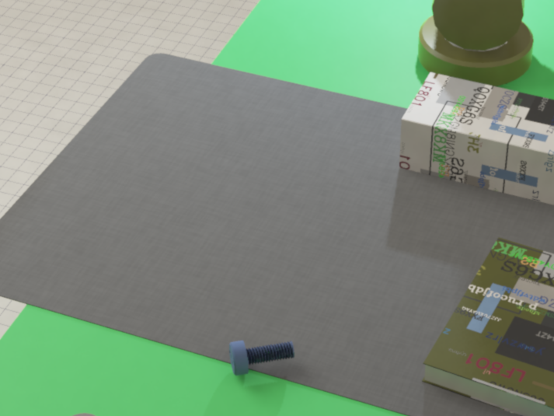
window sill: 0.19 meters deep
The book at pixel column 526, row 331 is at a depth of 1.3 meters.
